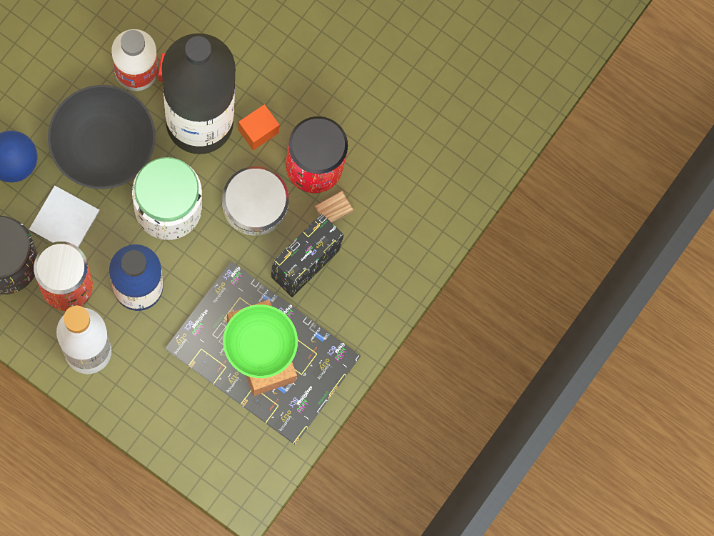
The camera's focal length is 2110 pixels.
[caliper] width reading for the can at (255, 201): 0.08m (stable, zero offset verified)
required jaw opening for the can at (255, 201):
0.08m
